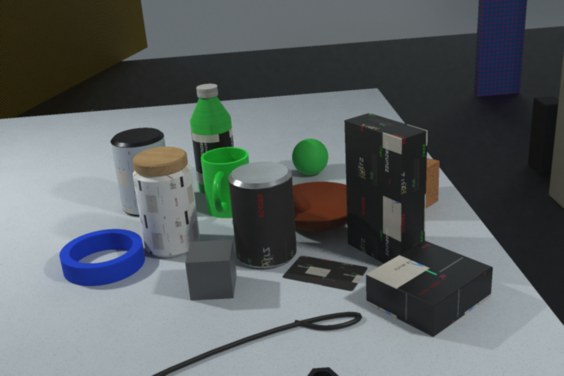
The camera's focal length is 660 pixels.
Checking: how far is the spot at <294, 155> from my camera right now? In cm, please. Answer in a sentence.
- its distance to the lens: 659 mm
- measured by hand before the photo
You said it's 65.9cm.
